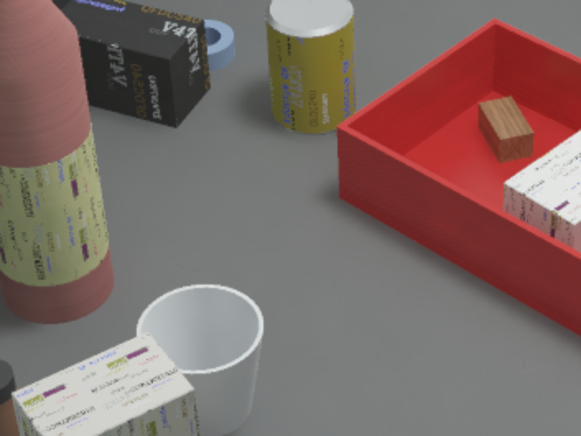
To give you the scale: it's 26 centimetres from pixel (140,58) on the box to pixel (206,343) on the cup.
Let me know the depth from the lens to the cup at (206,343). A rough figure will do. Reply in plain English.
The camera is 106 centimetres from the cup at (206,343).

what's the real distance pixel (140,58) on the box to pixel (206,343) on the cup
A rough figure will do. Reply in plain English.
26 centimetres, as you mentioned.

